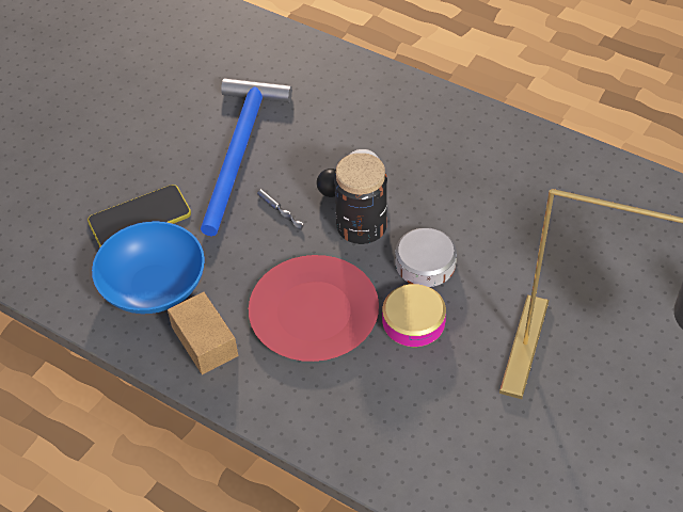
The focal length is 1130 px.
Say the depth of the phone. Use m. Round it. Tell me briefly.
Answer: The phone sits about 1.7 m away.
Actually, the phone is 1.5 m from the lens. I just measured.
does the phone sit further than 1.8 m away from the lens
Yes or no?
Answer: no
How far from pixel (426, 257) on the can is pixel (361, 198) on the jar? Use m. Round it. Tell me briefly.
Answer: It comes to 0.1 m.
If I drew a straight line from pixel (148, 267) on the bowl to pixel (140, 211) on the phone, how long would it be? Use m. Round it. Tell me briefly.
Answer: Straight line: 0.1 m.
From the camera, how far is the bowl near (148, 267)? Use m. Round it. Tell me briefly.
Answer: It's 1.4 m away.
